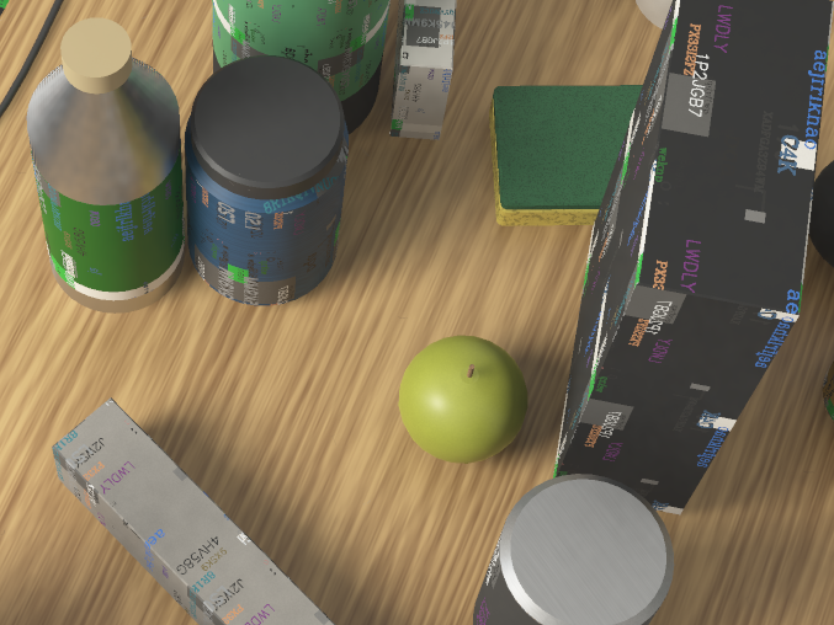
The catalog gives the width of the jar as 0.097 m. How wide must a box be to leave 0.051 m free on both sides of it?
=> 0.199 m
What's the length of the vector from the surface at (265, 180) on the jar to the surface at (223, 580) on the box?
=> 0.242 m
